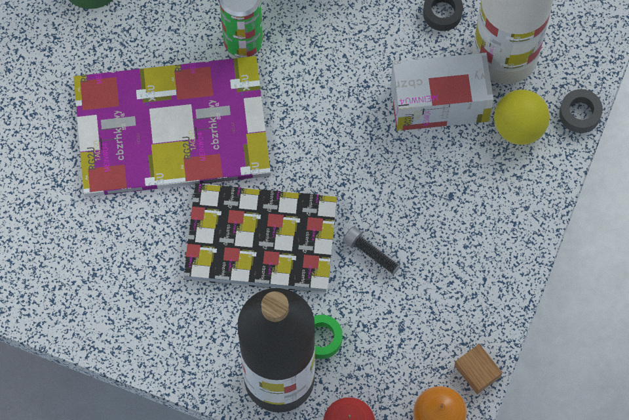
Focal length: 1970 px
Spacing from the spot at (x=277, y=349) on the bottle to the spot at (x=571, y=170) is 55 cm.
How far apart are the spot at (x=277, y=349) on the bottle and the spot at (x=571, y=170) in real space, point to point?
55 cm
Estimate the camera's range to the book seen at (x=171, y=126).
257 cm
